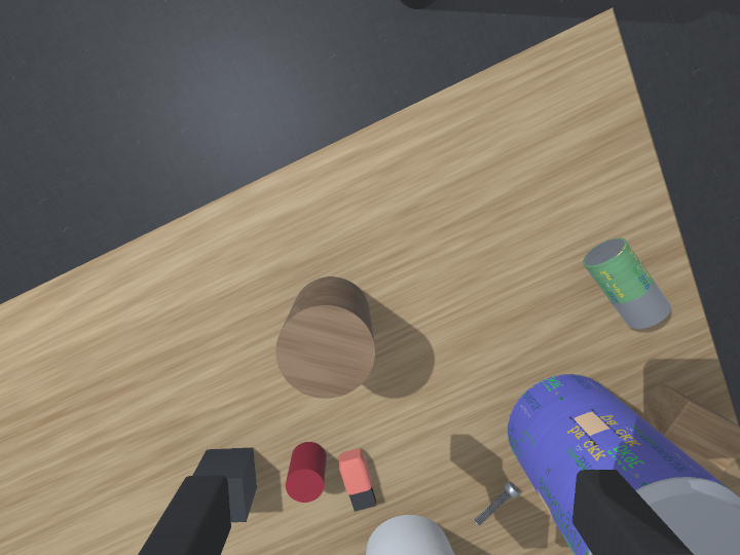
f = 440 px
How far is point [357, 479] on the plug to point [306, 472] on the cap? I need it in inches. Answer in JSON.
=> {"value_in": 1.5}
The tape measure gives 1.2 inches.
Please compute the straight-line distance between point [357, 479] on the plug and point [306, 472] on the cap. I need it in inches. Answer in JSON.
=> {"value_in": 1.2}
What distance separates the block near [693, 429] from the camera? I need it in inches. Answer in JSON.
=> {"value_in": 8.4}
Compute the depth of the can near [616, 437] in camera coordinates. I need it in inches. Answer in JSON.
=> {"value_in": 6.7}
